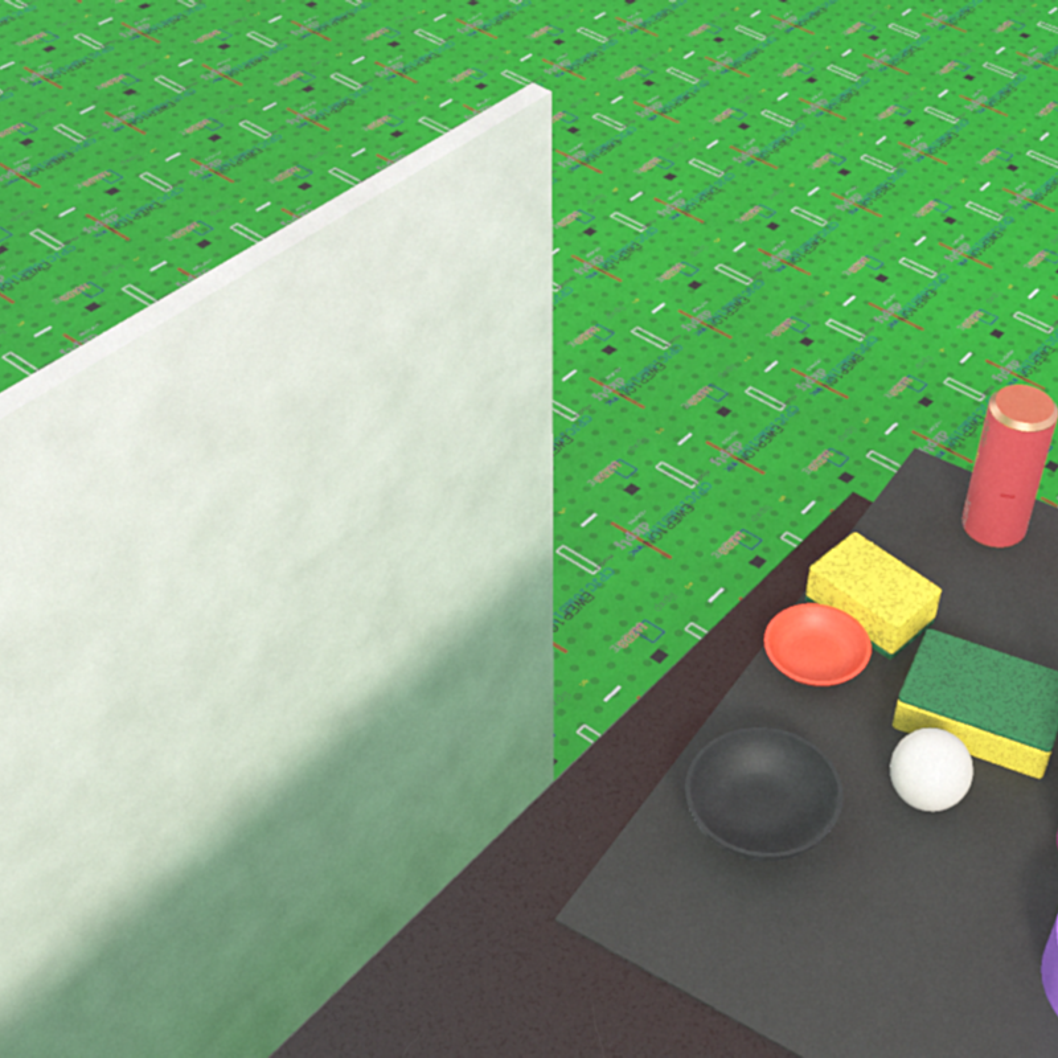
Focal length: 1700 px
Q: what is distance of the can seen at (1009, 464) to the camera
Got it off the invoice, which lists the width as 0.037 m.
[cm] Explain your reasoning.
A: Actual span ≈ 3.7 cm, as given
Opposite edges: (976, 458), (1040, 474)
Apparent span = √((1040 − 976)² + (474 − 458)²) = 66 px
Depth = focal length × actual span ÷ apparent span = 1700 × 3.7 ÷ 66 = 95.3 cm
